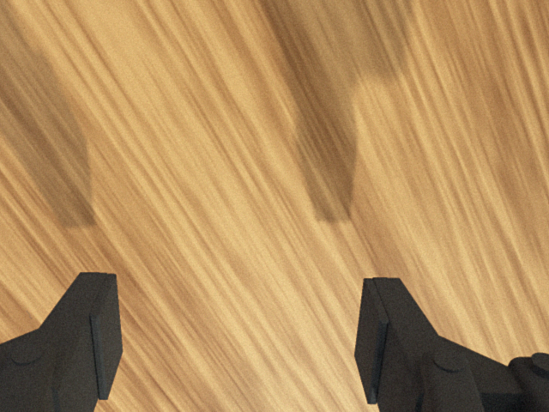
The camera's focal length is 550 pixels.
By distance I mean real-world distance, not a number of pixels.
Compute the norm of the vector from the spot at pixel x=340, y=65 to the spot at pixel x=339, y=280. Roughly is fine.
Just about 2 inches.
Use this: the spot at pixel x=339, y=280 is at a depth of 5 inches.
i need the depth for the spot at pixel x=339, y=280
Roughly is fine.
Depth: 5 inches.
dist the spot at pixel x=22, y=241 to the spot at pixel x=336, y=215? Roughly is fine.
It comes to 3 inches.
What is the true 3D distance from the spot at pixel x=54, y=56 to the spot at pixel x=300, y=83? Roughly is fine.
2 inches
